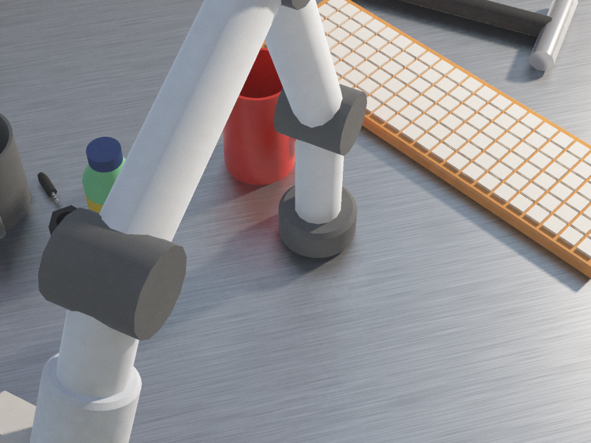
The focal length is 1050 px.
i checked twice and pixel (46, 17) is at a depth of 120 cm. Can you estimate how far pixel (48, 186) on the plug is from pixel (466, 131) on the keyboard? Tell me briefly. I get 41.9 cm.
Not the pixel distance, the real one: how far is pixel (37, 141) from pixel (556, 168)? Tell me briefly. It comes to 52.3 cm.
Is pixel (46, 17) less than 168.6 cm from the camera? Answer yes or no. yes
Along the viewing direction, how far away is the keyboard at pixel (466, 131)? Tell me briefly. That's 106.6 cm.
